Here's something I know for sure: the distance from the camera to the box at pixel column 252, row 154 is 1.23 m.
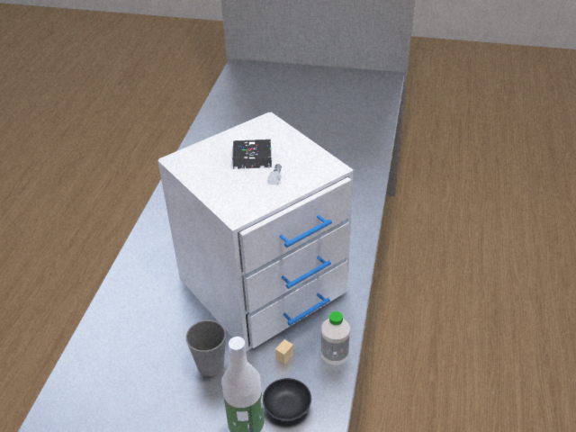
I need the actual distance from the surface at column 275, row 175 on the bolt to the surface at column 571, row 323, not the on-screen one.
1.22 m.
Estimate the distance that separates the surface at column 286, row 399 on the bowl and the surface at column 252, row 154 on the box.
0.45 m.
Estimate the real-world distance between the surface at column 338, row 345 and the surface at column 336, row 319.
0.05 m.
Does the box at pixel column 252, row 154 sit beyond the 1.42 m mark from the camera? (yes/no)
No.
